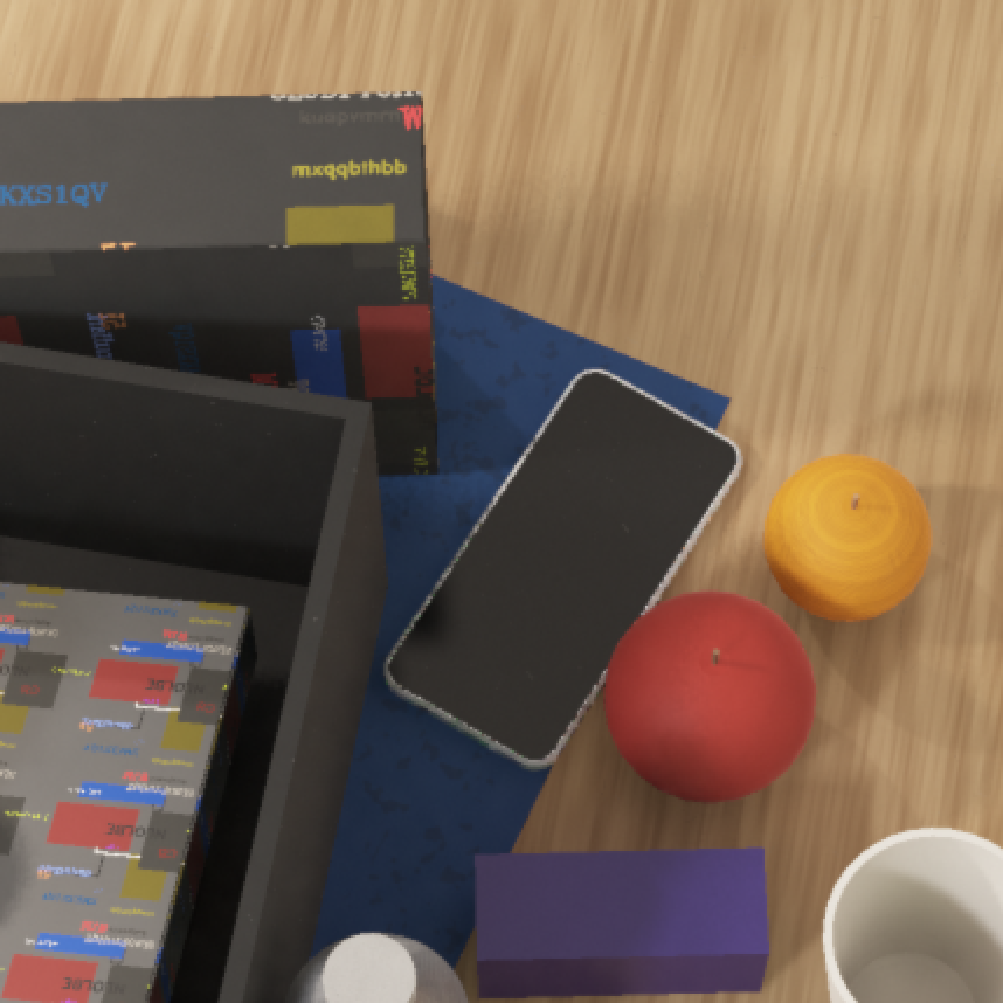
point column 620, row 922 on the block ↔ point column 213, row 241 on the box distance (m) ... 0.29
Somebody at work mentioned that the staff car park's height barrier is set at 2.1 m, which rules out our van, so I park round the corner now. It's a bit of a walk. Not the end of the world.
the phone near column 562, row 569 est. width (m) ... 0.08
